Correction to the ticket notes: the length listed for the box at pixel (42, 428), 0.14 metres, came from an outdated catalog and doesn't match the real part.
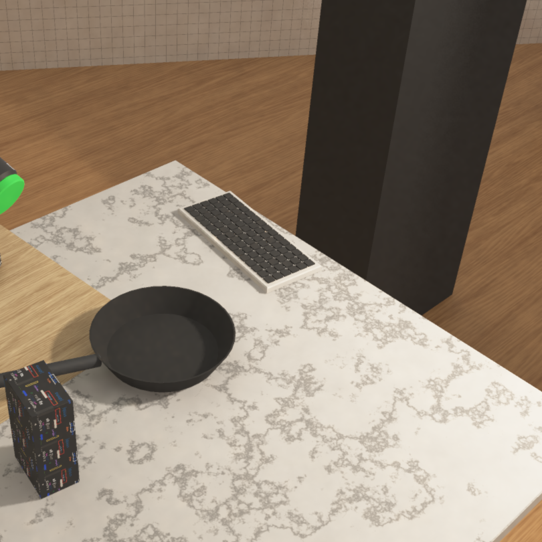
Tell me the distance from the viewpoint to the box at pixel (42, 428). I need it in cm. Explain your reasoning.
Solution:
Actual size ≈ 19.0 cm
Opposite edges: (34, 363), (53, 493)
Apparent size = sqrt((53 - 34)^2 + (493 - 363)^2) = 131 px
Focal length ≈ 930 px
Depth = focal length * actual size / apparent size = 930 * 19.0 / 131 = 134.9 cm
